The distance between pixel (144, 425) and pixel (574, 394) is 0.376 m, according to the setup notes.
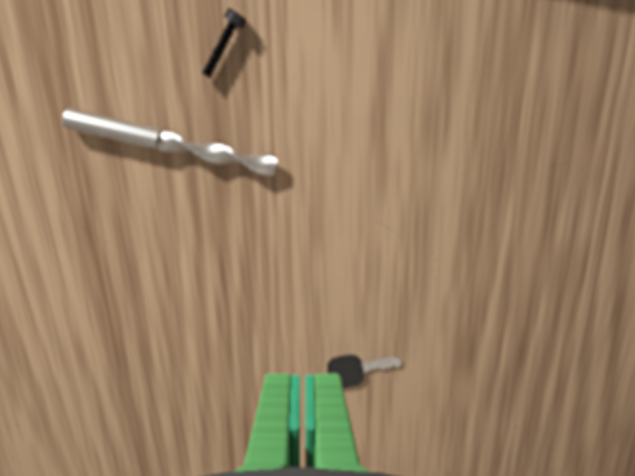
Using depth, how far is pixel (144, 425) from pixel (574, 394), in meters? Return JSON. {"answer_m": 0.376}
